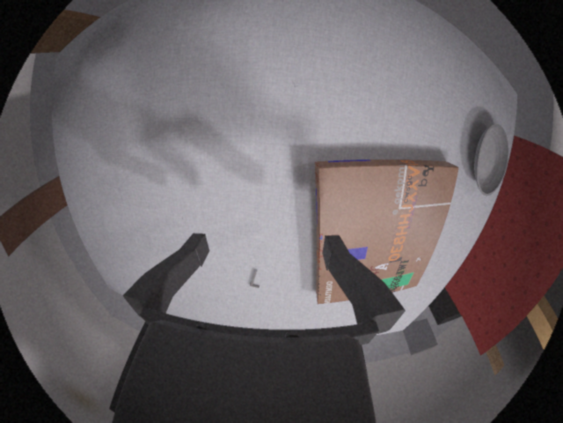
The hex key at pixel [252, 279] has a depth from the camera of 214 mm.
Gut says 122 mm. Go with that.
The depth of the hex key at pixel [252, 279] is 214 mm.
